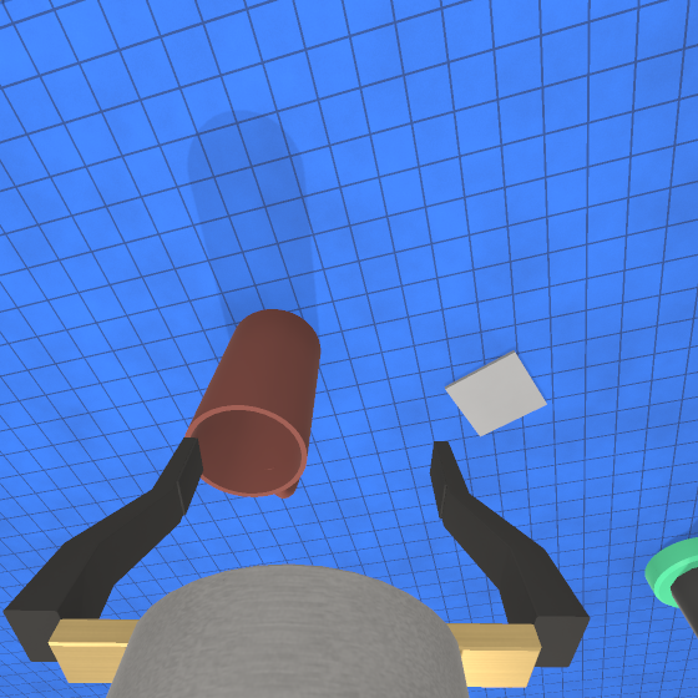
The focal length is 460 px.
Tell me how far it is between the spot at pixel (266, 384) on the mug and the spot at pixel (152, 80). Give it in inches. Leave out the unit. 7.1
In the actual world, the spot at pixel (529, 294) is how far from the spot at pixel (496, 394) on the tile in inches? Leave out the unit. 3.3
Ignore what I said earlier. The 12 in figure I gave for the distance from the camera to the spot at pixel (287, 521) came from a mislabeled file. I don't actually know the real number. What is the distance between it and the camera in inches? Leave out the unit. 17.4
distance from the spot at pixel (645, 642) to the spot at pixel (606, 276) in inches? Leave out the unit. 19.2
